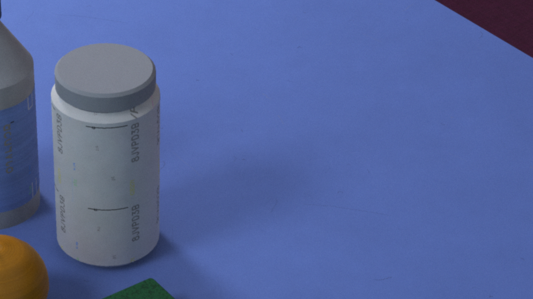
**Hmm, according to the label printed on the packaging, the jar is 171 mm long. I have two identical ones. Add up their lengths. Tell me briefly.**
That comes to 342 mm.

